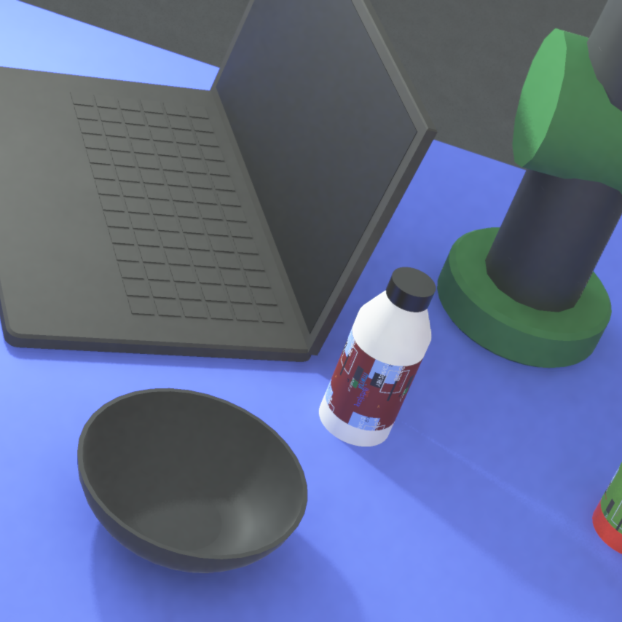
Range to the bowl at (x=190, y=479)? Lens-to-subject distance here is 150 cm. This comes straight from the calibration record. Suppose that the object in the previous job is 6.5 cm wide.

150 cm.

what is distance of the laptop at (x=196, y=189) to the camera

180.7 cm.

